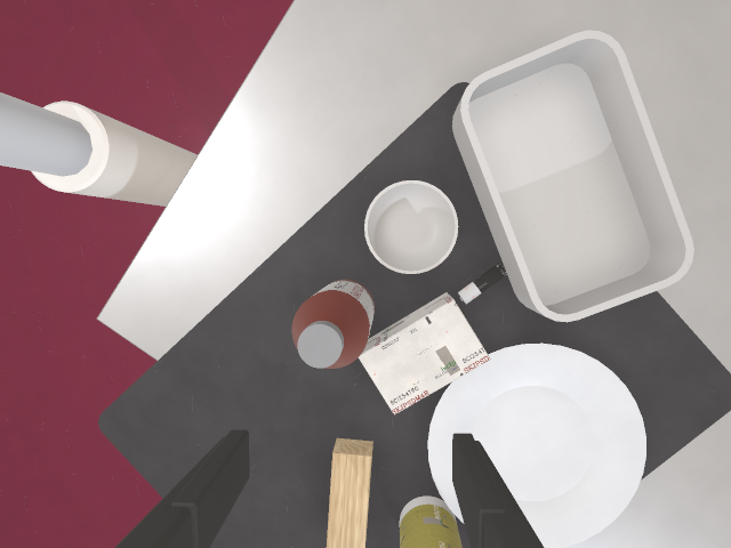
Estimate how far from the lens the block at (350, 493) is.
The camera is 17.5 inches from the block at (350, 493).
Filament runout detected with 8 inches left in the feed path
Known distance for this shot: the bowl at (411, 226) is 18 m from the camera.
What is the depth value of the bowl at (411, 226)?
About 17.7 inches, going by the photo. Is 18 m a typo?
